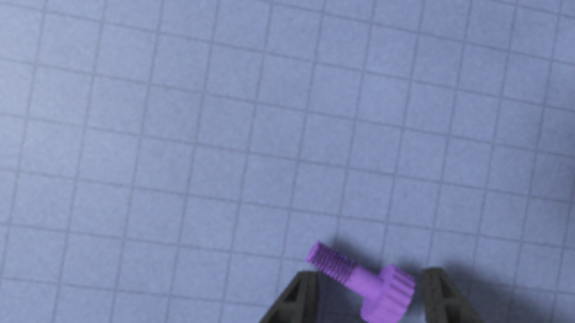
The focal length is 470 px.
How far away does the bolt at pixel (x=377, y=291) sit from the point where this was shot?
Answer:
10.9 cm
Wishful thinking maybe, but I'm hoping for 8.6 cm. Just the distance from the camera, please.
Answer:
10.9 cm
